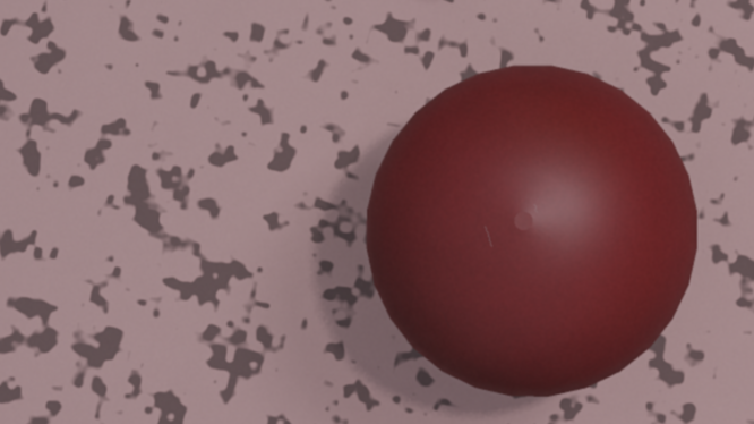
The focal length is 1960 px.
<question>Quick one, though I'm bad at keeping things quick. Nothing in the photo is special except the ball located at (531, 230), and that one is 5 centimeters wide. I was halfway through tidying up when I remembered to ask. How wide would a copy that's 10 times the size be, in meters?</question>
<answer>That would be 0.5 metres.</answer>
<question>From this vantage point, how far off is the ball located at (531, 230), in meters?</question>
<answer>The depth is 0.283 metres.</answer>
